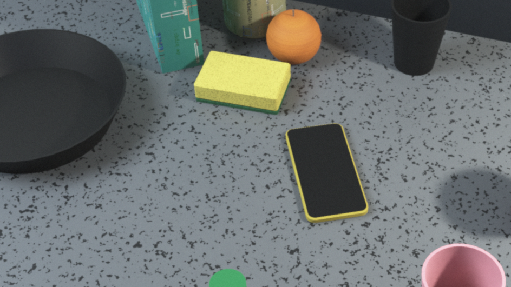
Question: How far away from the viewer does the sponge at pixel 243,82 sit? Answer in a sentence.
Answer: The range from the camera to the sponge at pixel 243,82 is 103.3 cm.

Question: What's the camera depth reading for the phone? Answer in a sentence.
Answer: The depth of the phone is 96.8 cm.

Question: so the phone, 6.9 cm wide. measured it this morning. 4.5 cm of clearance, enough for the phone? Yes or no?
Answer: no

